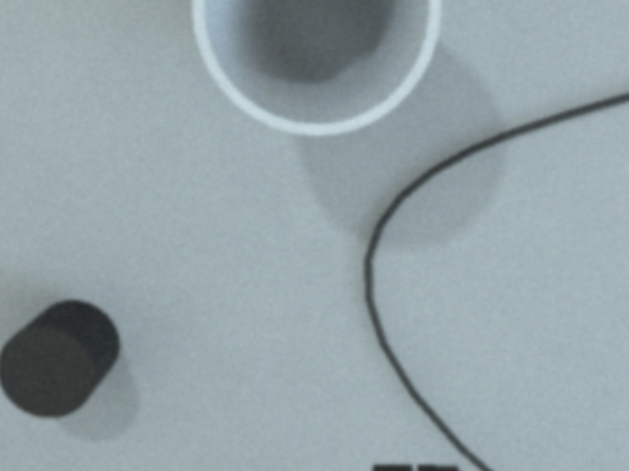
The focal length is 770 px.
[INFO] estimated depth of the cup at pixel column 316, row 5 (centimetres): 27.1
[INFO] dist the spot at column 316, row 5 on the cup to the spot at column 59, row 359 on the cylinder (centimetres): 15.6
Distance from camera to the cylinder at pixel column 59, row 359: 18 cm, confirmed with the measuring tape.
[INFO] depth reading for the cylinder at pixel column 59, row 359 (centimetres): 18
